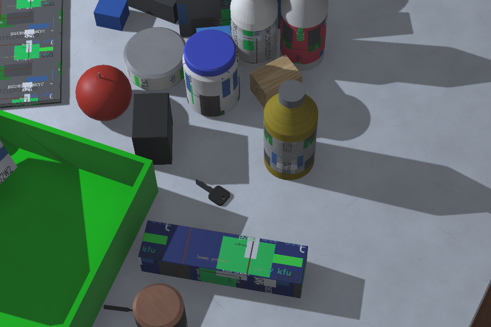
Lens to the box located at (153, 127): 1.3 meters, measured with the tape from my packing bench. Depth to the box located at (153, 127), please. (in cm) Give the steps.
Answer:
Depth ≈ 130.0 cm (from the question)
No estimate is needed, so the answer is 130.0 cm.
